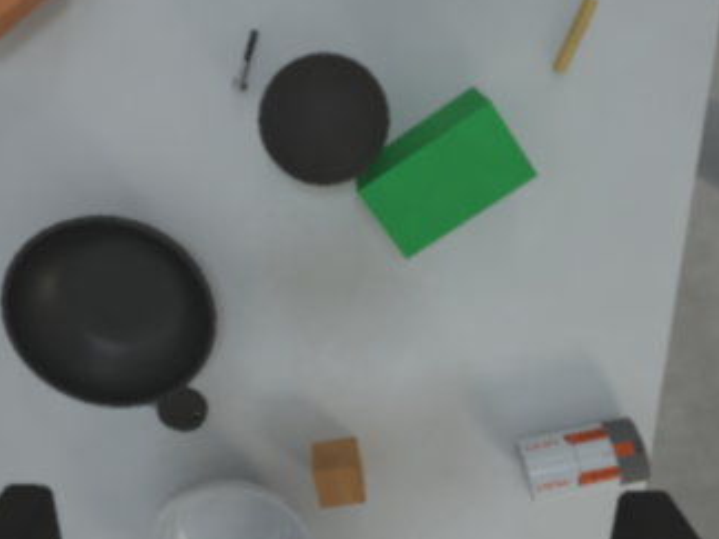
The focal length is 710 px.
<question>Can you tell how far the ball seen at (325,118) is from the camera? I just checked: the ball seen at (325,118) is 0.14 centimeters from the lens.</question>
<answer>That 0.14 centimeters doesn't fit this picture. I'd estimate 27.4 centimeters.</answer>
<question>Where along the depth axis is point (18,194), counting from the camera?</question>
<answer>Close to 33.7 centimeters.</answer>
